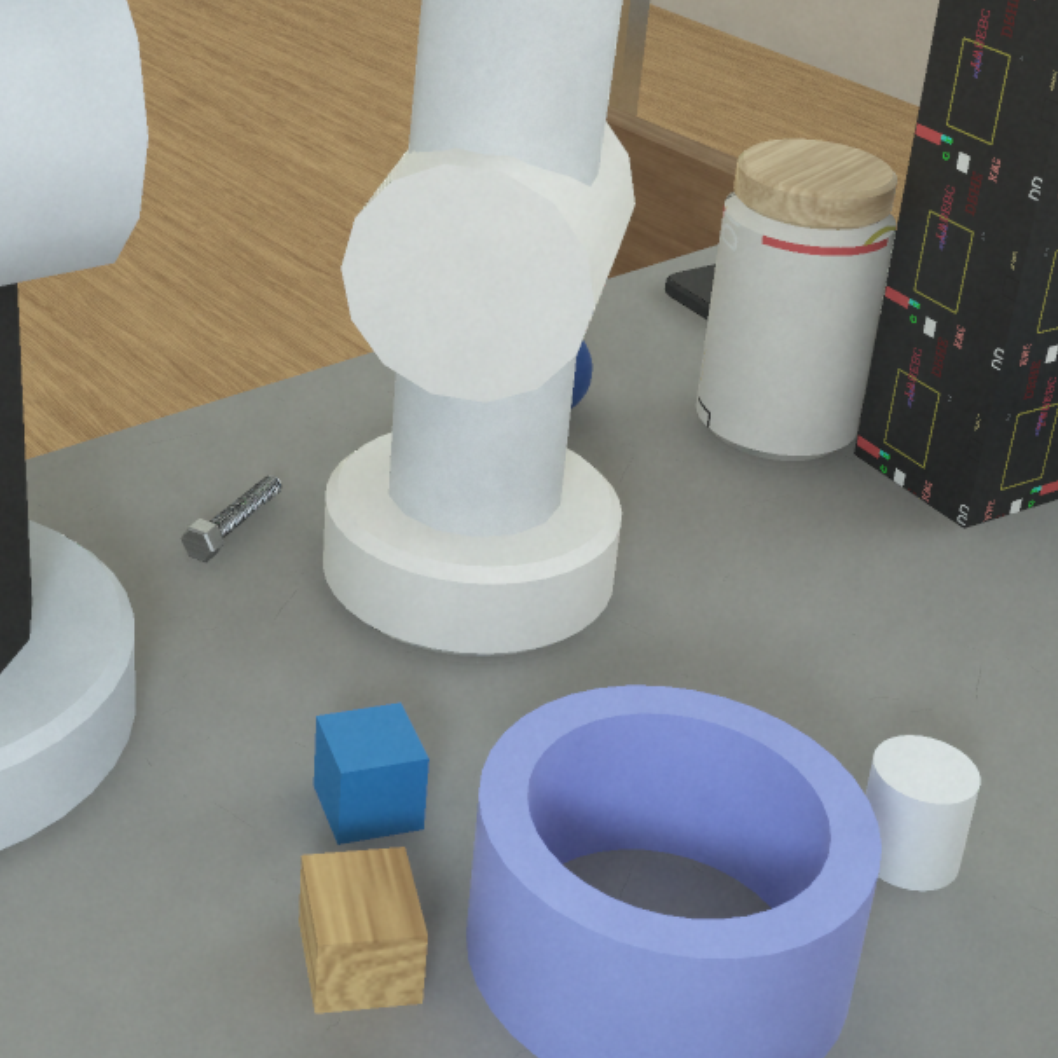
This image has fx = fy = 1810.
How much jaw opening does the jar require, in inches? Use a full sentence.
The width across the jar works out to 2.4 inches.

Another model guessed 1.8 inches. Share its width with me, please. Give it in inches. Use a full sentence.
The true width of the jar is 2.4 inches.

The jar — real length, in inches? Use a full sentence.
The span of the jar along its longest direction is 4.9 inches.

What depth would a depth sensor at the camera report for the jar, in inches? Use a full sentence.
The range from the camera to the jar is 26.7 inches.

